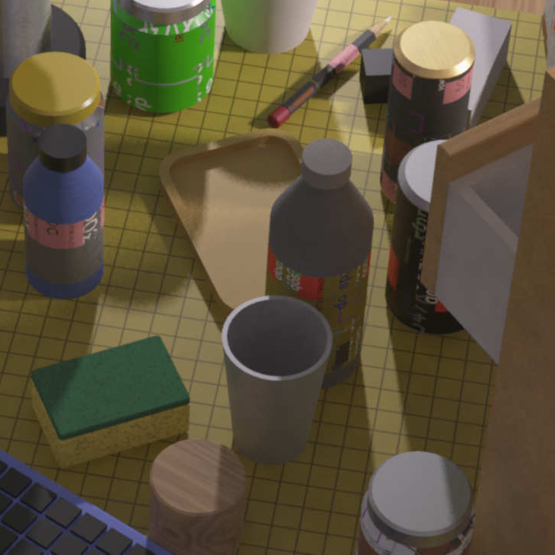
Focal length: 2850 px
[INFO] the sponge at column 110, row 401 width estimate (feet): 0.2
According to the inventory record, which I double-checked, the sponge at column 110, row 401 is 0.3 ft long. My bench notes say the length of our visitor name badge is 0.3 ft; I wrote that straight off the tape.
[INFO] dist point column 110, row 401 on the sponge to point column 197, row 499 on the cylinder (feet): 0.3
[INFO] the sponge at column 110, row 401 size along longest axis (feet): 0.3
